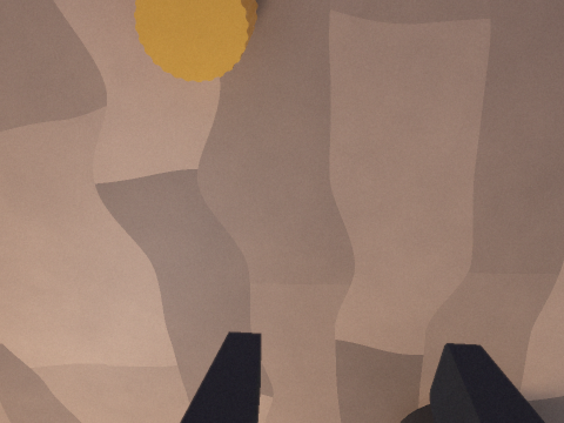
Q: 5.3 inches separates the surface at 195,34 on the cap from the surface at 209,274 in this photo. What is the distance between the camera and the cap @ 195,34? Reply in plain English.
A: The camera is 6.5 inches from the cap @ 195,34.
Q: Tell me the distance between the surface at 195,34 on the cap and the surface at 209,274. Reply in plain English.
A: Straight line: 5.3 inches.
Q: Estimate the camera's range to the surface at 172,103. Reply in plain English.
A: The camera is 8.2 inches from the surface at 172,103.
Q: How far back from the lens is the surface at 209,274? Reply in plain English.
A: 10.3 inches.
